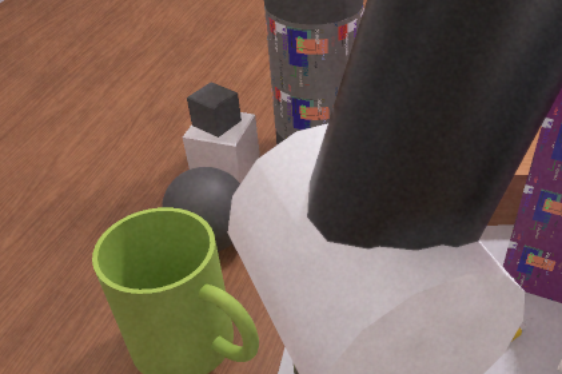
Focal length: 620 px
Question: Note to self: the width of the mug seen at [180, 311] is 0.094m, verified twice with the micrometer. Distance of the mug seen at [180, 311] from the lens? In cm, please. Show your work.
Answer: Real span ~ 9.4 cm (from the question)
Edges: (115, 319), (220, 274)
Span in pixels = sqrt((220 - 115)**2 + (319 - 274)**2) = 114 px
Depth = focal length * real span / span in pixels = 620 * 9.4 / 114 = 51.1 cm
